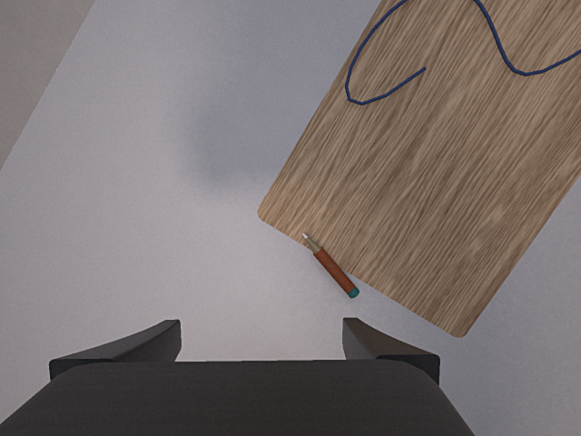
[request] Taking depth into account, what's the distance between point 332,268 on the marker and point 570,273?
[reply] roughly 9.8 in
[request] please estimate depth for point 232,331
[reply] roughly 14.5 in
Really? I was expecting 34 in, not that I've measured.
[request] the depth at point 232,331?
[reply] roughly 14.5 in
